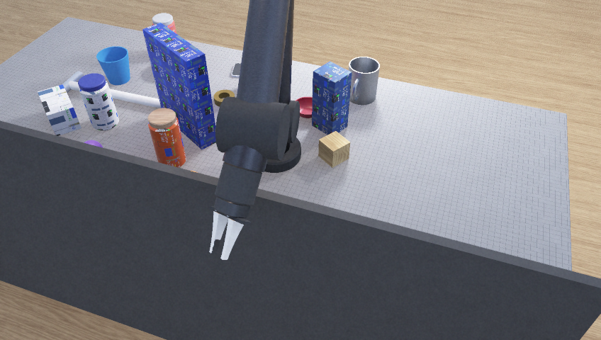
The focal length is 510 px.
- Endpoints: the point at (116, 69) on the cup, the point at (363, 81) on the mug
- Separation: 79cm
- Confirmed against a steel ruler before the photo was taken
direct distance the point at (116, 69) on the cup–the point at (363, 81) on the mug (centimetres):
79
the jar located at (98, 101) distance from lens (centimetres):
143.8
